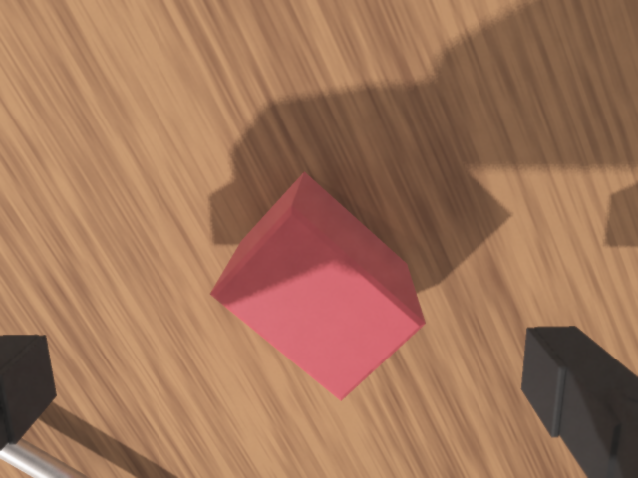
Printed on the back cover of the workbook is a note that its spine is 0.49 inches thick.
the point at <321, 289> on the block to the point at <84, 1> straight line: 4 inches
